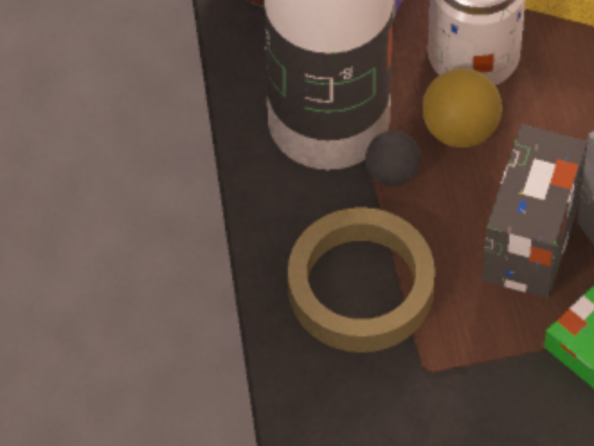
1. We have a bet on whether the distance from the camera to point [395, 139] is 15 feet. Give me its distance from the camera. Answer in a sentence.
Point [395, 139] is at a depth of 7.7 feet.
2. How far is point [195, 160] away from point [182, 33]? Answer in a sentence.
Point [195, 160] and point [182, 33] are 0.5 feet apart.
